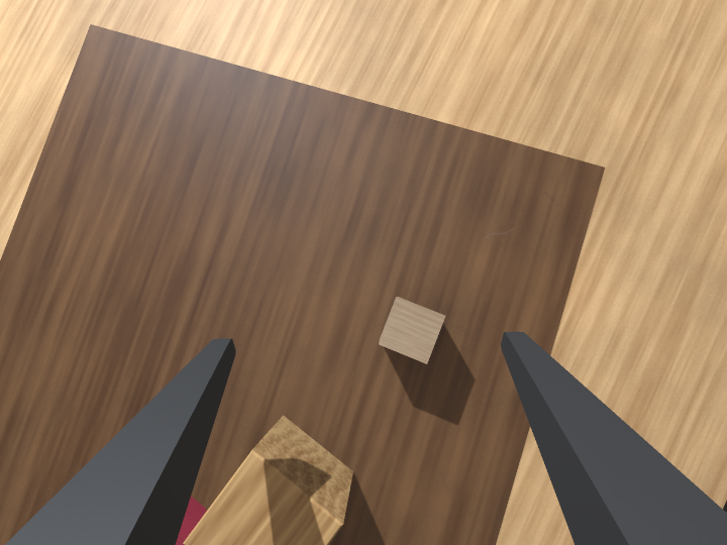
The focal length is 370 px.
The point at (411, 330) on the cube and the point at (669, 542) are 10.1 cm apart.
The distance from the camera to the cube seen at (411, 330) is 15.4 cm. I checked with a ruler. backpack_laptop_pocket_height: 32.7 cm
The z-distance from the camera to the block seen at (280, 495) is 13.2 cm.
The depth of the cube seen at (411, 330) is 15.4 cm.
